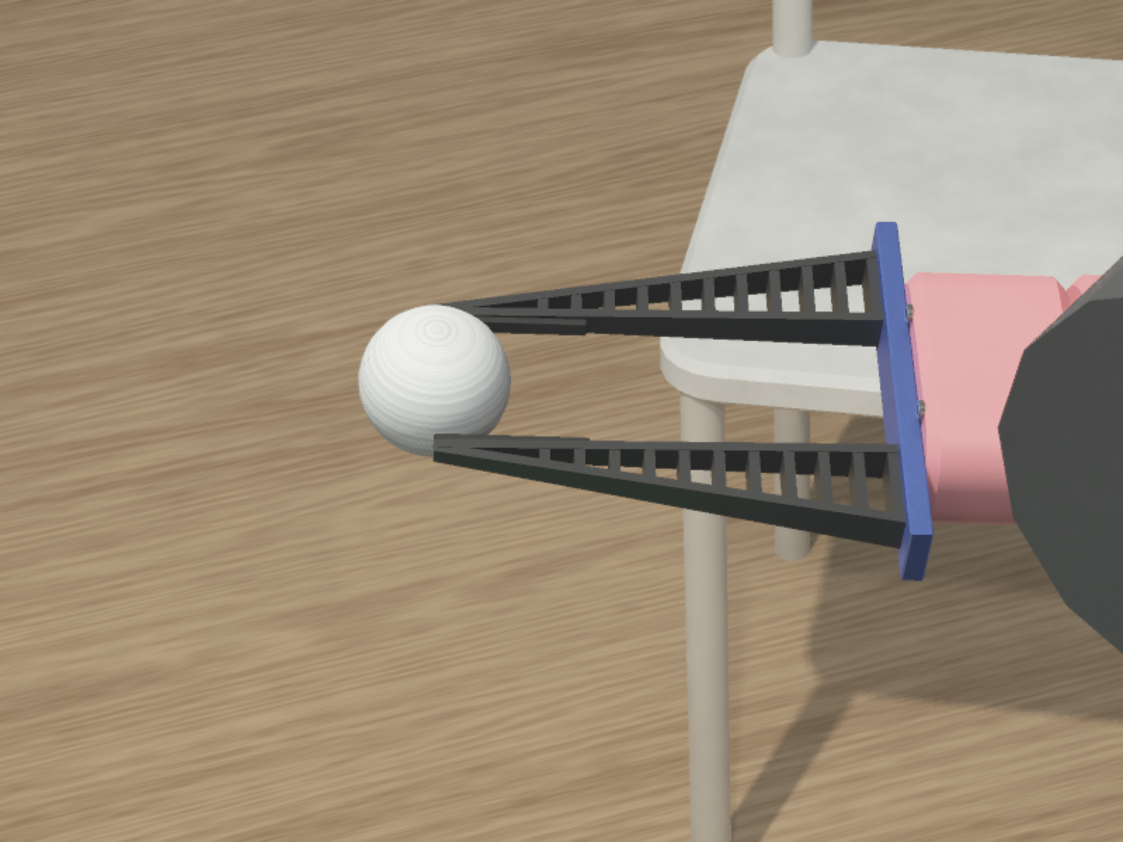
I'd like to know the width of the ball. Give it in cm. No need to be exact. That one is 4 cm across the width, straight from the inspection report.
4
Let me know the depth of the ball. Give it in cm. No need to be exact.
84
